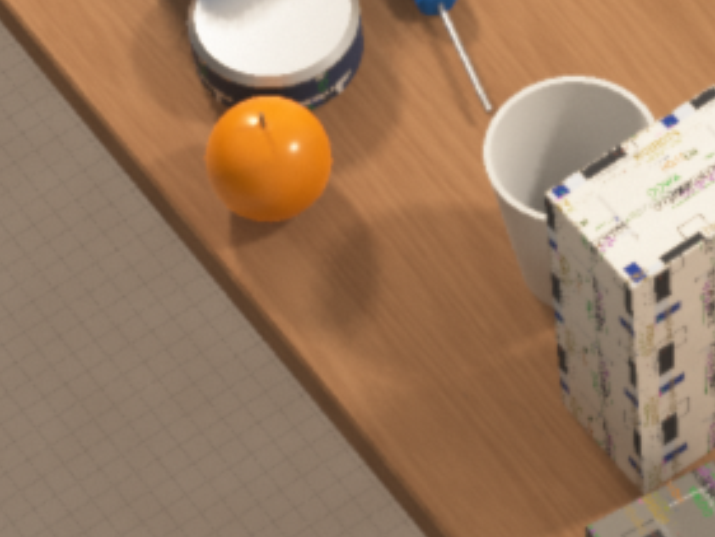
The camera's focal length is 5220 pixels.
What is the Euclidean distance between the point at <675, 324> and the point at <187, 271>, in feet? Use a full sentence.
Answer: The point at <675, 324> and the point at <187, 271> are 3.6 ft apart.
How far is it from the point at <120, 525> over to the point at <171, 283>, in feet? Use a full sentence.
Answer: The direct distance between the point at <120, 525> and the point at <171, 283> works out to 0.6 ft.
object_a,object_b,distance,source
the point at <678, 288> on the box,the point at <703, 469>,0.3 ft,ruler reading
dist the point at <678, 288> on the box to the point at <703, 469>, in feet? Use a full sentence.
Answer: A straight line from the point at <678, 288> on the box to the point at <703, 469> would be 0.3 ft long.
